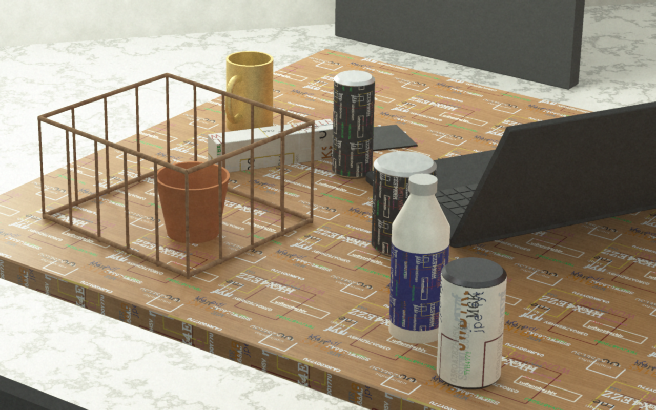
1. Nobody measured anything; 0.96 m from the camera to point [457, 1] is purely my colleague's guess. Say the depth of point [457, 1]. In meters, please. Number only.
4.7
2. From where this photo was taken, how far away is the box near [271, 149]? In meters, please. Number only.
2.36
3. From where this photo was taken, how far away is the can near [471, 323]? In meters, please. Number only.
1.8
